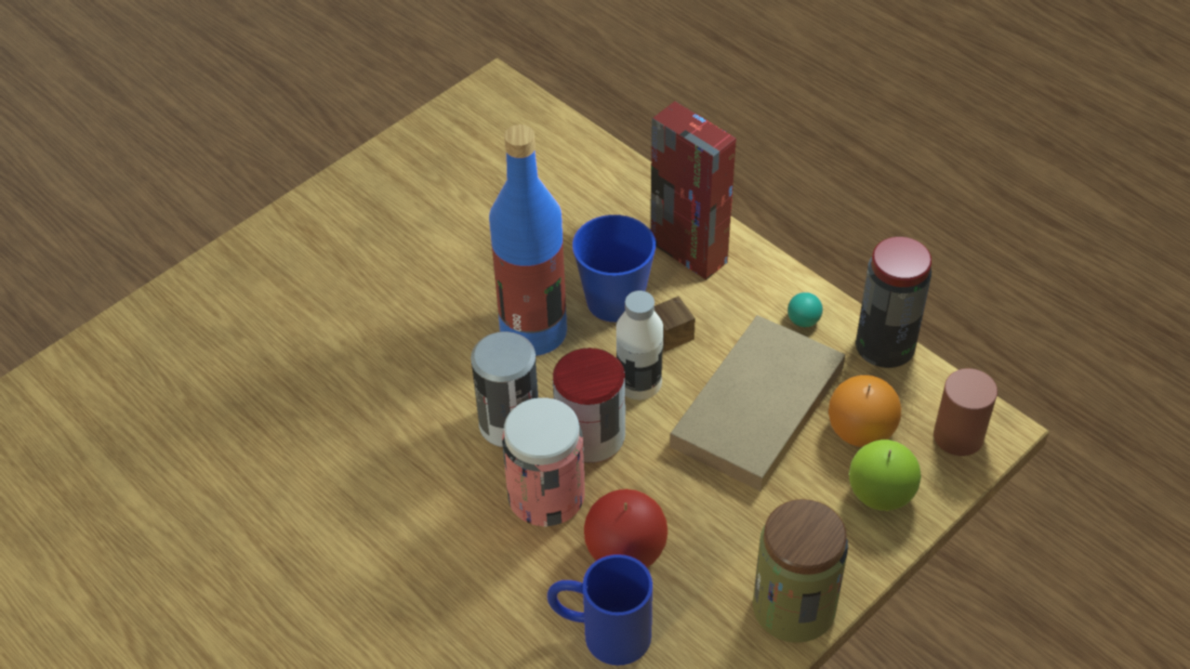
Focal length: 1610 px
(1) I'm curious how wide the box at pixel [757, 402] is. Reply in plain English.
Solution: The width across the box at pixel [757, 402] works out to 0.12 m.
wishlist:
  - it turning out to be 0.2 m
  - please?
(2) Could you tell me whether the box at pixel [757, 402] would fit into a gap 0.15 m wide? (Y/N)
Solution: Y.
